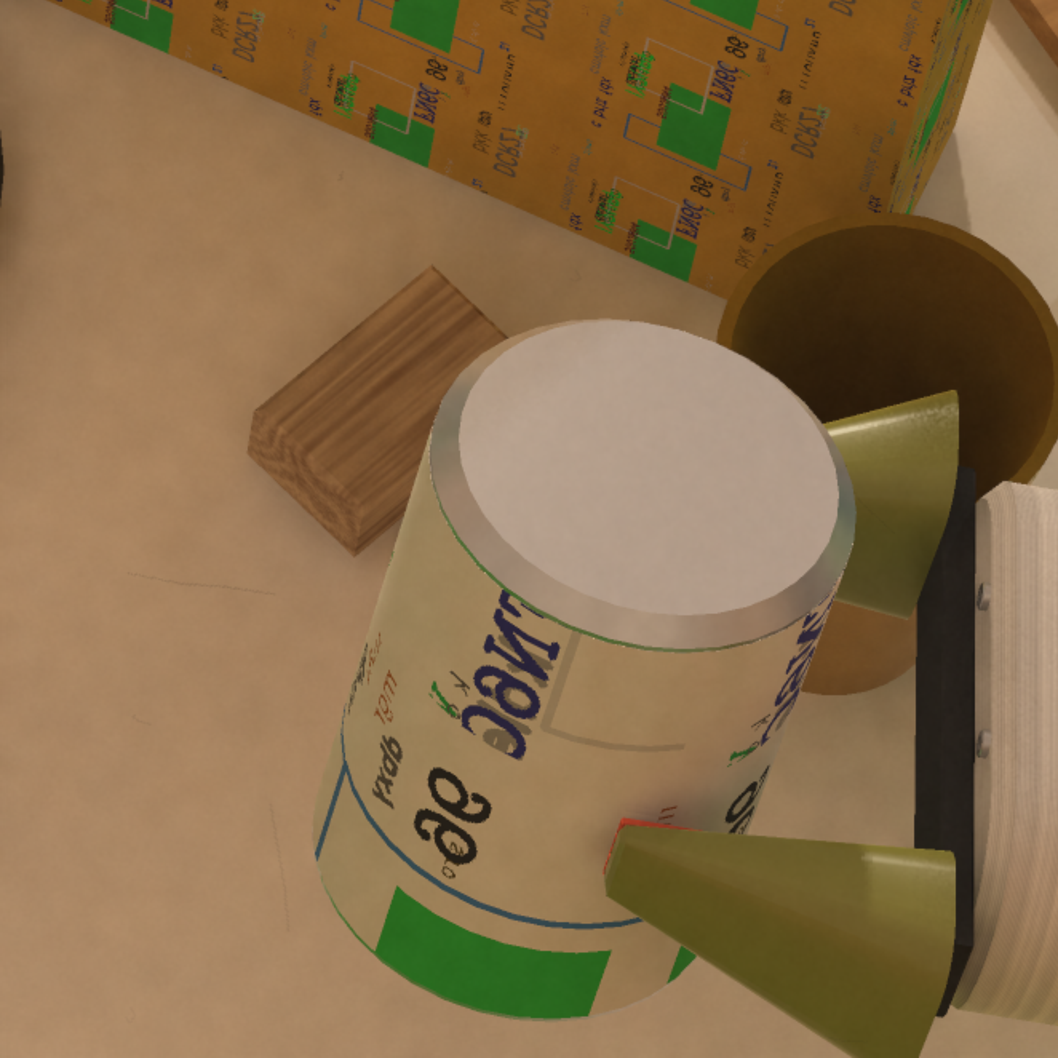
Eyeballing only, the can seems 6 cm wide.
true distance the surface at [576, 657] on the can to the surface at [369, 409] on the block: 34 cm
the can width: 7 cm
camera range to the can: 149 cm
